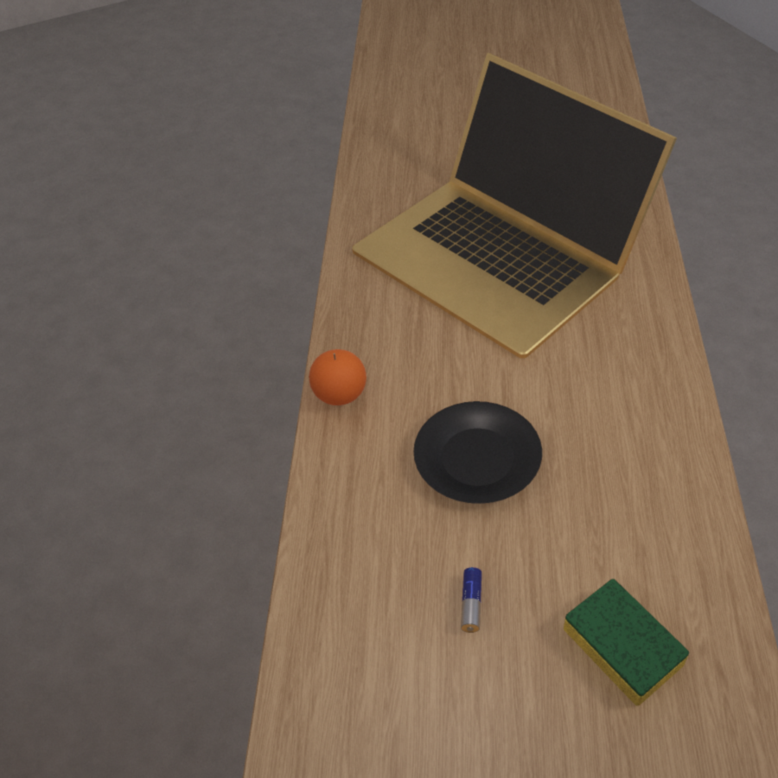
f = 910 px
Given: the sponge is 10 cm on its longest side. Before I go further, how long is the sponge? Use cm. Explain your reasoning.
Real size: about 10.0 cm, as given
No estimate is needed, so the answer is 10.0 cm.
